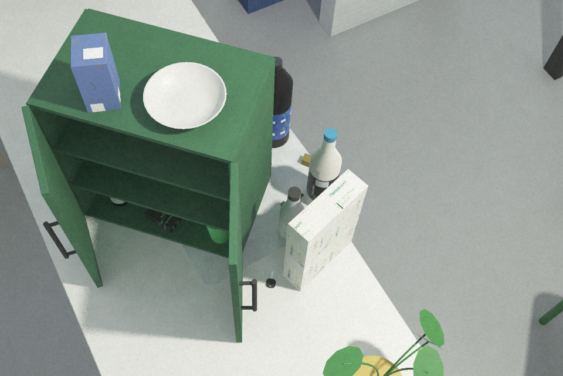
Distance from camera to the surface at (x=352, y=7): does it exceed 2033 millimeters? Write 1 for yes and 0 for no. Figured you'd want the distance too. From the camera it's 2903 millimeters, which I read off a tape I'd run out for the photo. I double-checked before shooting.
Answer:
1
